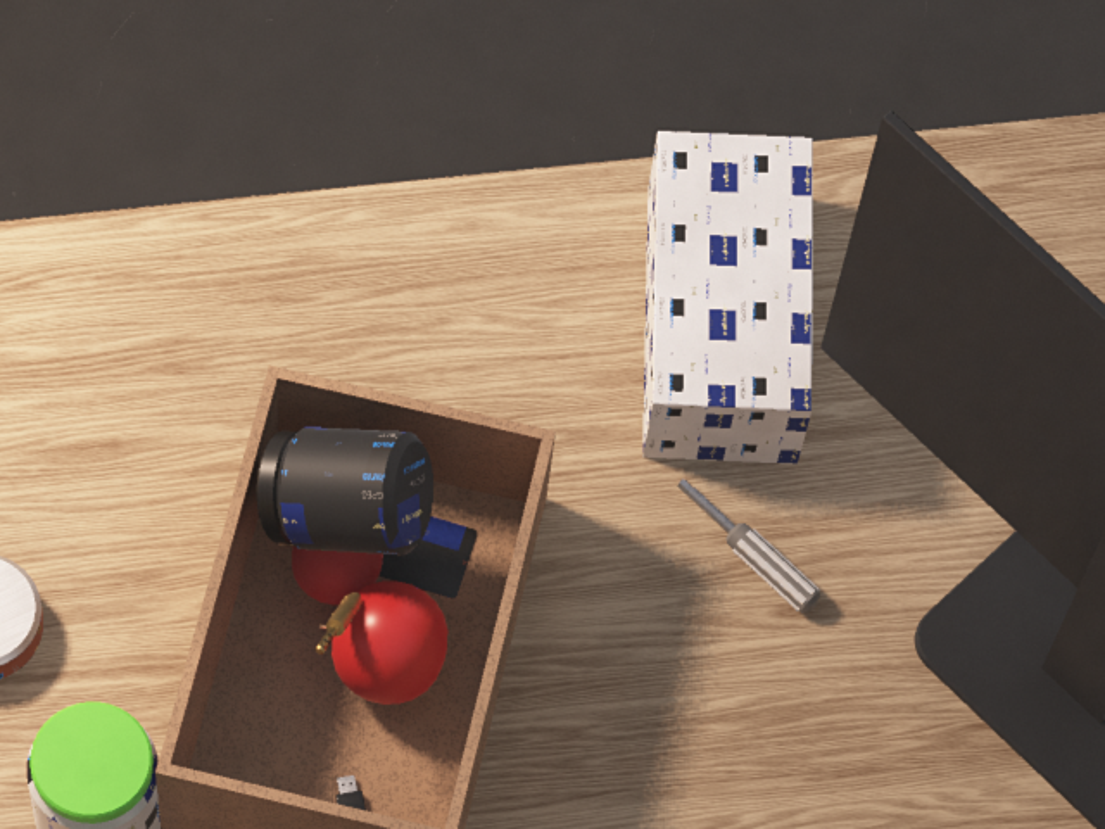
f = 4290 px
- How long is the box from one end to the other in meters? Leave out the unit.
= 0.2
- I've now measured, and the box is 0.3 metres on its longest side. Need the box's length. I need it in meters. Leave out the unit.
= 0.3
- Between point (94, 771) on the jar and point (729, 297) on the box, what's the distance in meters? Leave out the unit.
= 0.7
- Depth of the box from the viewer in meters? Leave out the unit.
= 3.9
